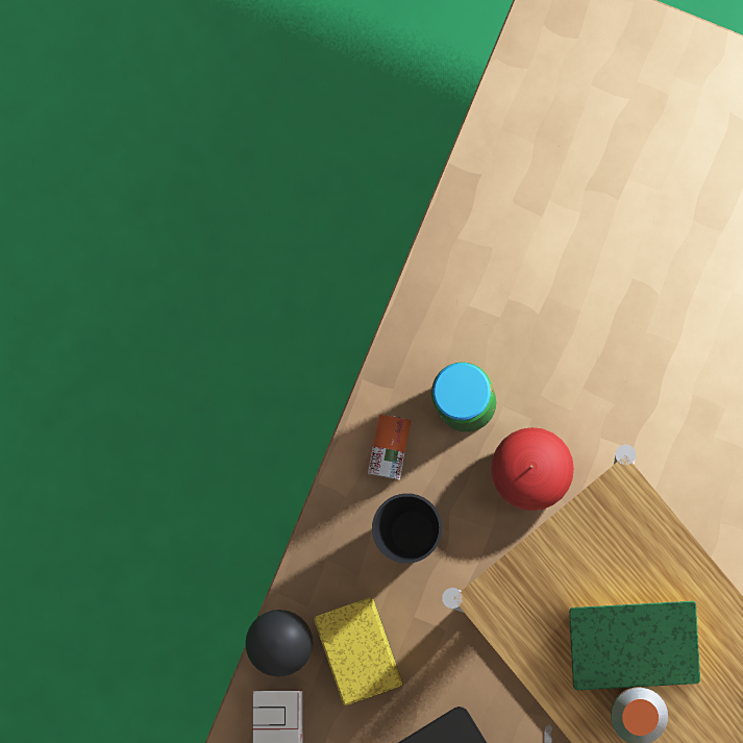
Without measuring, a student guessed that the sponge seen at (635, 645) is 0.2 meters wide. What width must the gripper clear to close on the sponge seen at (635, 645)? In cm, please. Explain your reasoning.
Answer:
Distance ≈ 274.7 cm
Edges: (632, 605), (636, 686)
Apparent size = √((636 − 632)² + (686 − 605)²) = 81 px
Focal length ≈ 3220 px
Physical size = distance × apparent size / focal length = 274.7 × 81 / 3220 = 6.9 cm
